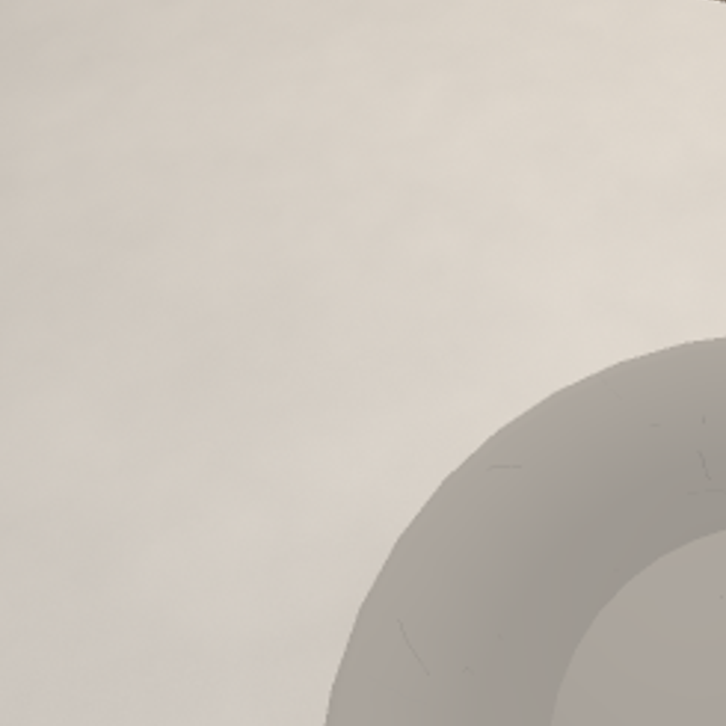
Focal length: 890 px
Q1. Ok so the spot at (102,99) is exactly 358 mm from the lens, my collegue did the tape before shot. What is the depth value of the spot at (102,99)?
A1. In camera coordinates, the spot at (102,99) has a depth of 358 mm.

